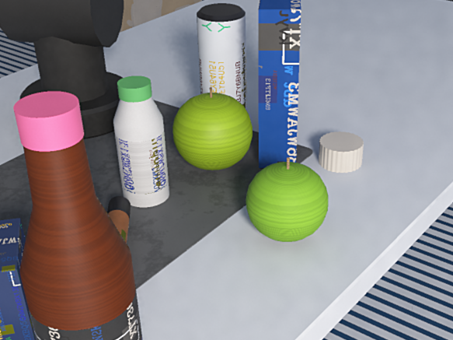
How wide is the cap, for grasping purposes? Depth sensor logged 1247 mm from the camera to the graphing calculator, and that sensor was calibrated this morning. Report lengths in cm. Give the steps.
Distance from the camera ≈ 73.2 cm
Opposite edges: (318, 152), (362, 152)
Span in the image = 362 − 318 = 44 px
Focal length ≈ 700 px
Real span = distance from the camera × span in the image / focal length = 73.2 × 44 / 700 = 4.6 cm
